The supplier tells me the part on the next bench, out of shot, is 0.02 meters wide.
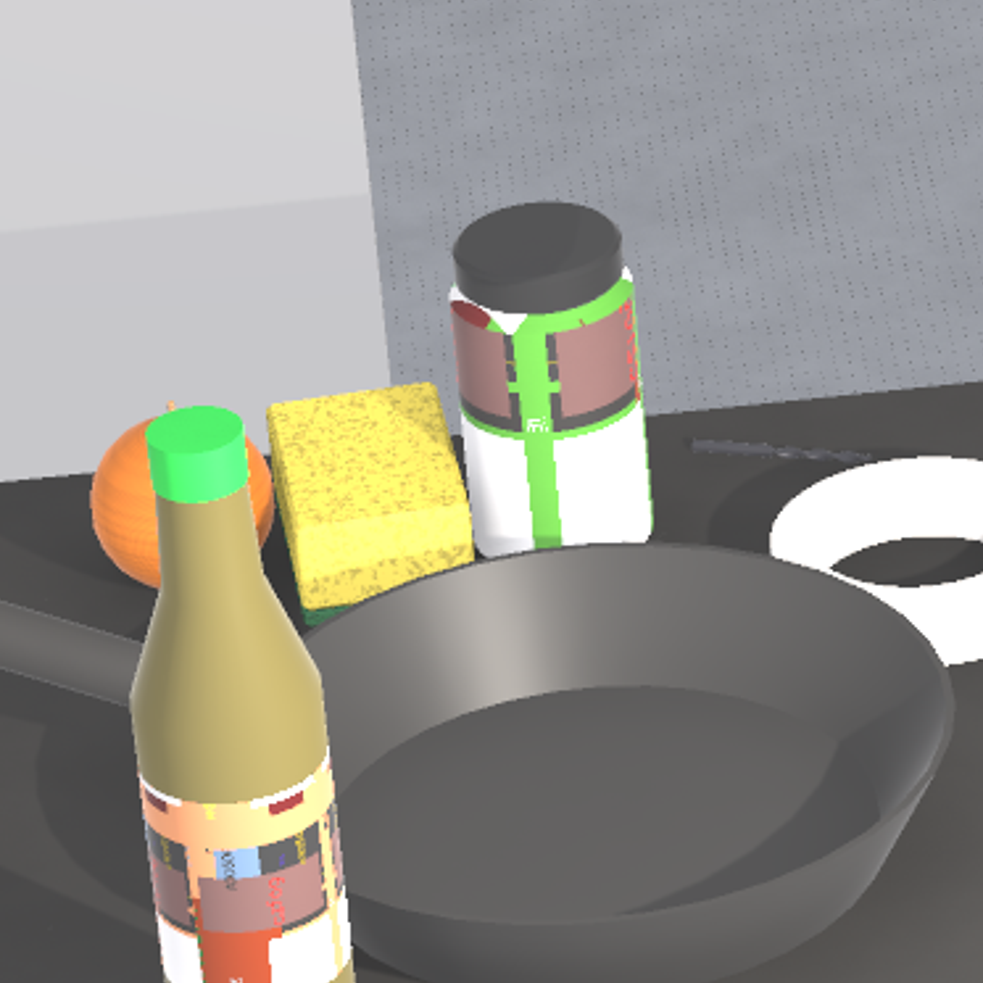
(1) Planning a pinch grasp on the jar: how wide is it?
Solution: 0.06 meters.
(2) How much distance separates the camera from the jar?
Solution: 2.75 meters.
